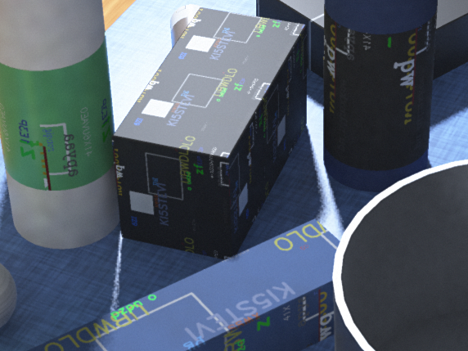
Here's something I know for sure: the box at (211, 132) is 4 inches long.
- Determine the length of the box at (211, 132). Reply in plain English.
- 4 inches.
